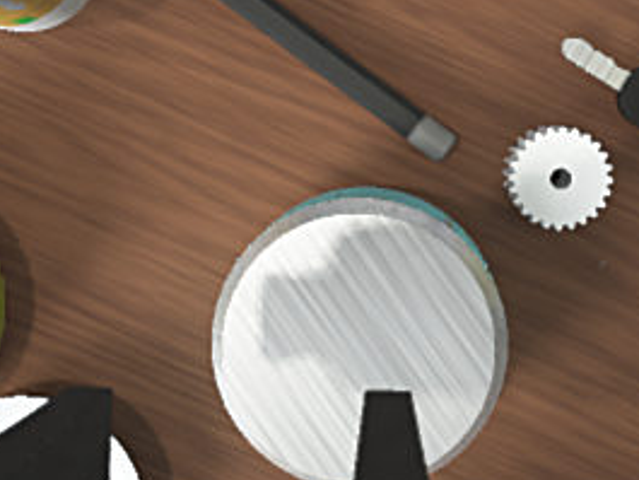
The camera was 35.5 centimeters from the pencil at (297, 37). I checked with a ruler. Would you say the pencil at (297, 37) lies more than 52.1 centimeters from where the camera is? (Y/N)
N
